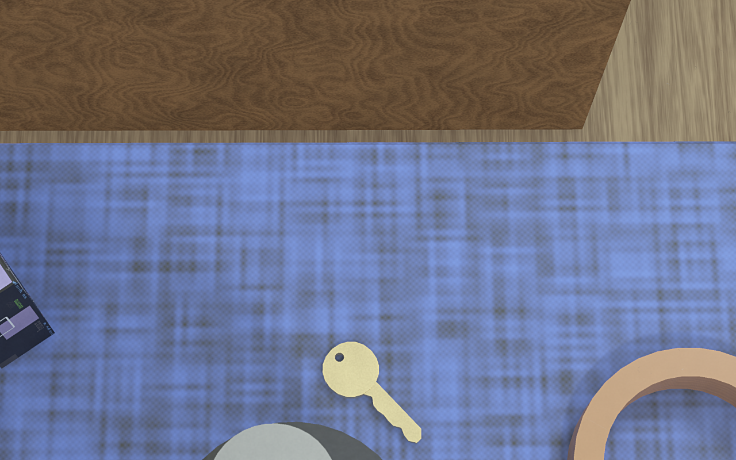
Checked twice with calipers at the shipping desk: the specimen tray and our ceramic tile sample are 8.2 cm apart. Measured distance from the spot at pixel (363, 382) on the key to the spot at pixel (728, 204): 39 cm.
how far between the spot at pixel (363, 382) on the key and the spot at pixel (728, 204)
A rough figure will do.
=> 39 cm
